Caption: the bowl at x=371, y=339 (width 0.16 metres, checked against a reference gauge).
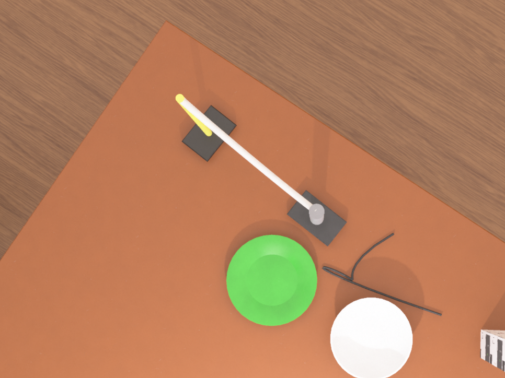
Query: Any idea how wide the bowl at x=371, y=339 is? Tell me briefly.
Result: 0.16 metres
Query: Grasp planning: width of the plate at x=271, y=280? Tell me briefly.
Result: 0.18 metres
